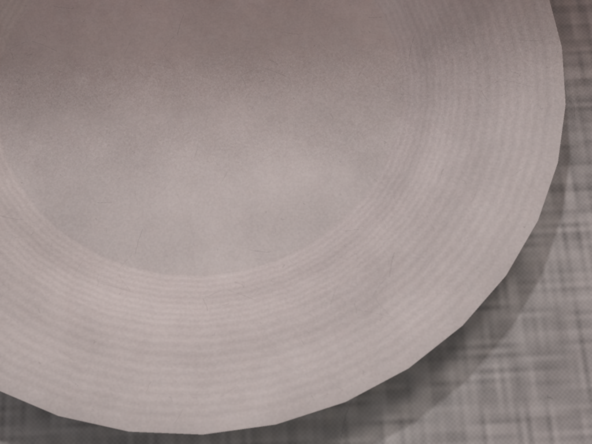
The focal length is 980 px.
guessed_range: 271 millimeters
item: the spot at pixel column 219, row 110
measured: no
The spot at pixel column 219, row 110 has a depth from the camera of 301 millimeters.
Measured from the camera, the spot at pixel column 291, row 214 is 289 millimeters away.
